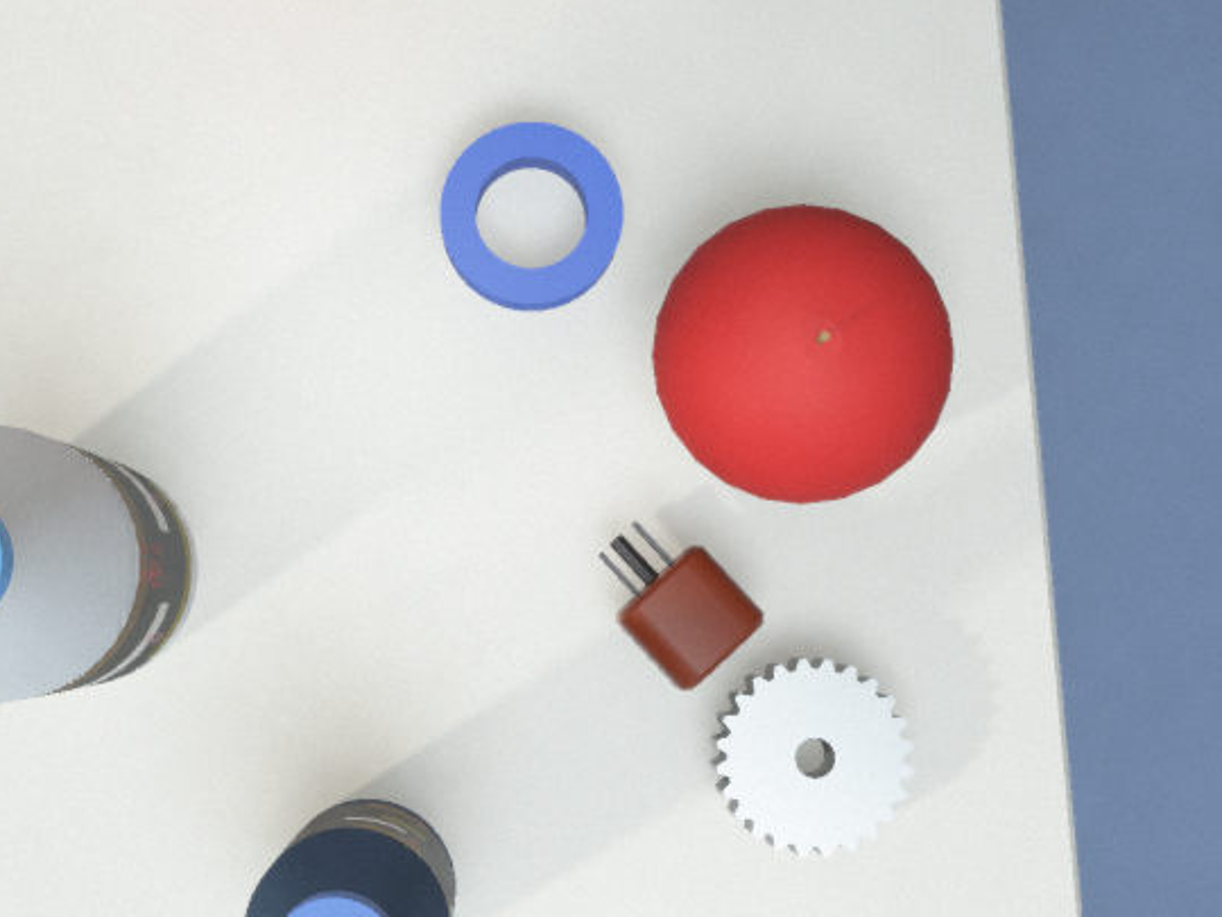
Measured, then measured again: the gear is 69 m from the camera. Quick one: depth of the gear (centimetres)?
I think there's been a mix-up: it looks like 68.7 centimeters, not 69 m.

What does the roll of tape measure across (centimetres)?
5.1 centimeters

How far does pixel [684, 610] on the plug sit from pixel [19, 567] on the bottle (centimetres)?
20.8 centimeters

